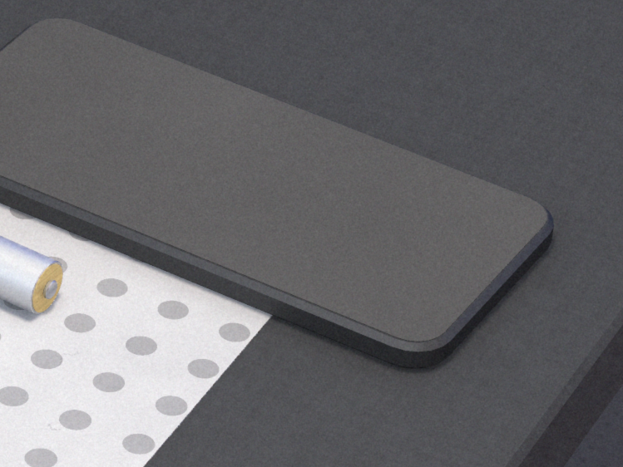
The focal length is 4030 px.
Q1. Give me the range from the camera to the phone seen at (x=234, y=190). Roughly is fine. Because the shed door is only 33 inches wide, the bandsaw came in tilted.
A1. Roughly 41 inches

